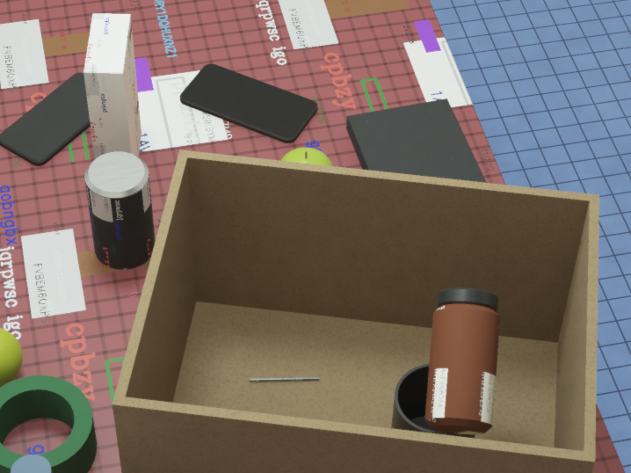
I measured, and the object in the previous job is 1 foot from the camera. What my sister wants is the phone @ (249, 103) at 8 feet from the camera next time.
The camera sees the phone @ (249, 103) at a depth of 6 feet.
